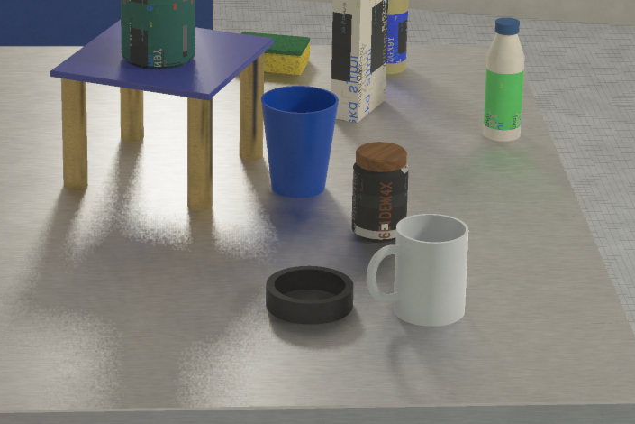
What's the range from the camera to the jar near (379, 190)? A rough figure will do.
about 2.6 m
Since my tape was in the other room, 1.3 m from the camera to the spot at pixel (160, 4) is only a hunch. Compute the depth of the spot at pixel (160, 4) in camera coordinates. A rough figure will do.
about 2.7 m
